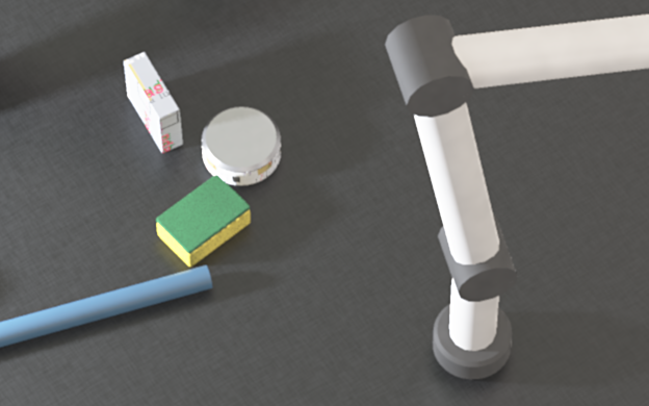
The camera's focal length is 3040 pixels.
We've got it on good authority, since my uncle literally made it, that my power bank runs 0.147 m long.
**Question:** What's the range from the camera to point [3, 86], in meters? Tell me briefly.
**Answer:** Looks like 3.38 m.

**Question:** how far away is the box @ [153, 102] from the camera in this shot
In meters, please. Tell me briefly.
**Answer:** 3.28 m from the camera.

